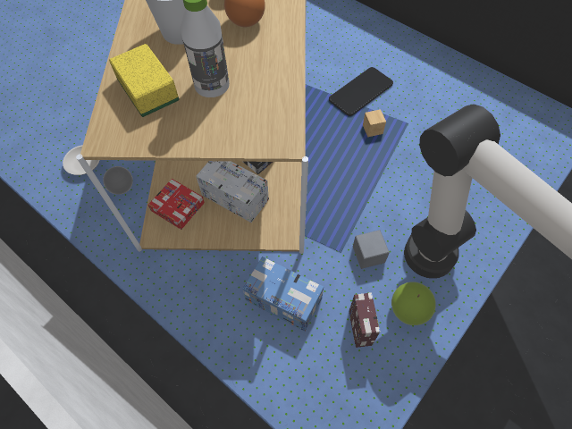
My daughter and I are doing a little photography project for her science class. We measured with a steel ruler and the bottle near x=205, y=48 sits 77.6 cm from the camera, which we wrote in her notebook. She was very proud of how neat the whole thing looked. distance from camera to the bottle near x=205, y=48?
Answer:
77.6 cm.
